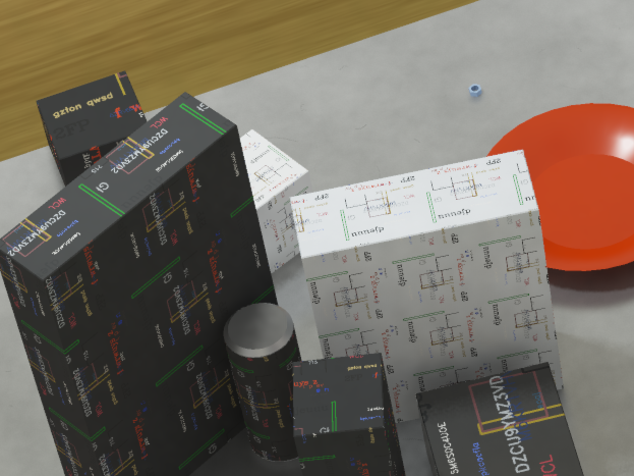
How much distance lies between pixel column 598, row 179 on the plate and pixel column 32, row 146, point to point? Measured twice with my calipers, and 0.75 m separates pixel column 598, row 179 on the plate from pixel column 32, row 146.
I get 0.75 m.
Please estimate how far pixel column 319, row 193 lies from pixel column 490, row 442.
Straight line: 0.22 m.
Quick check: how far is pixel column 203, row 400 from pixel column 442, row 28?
I get 0.48 m.
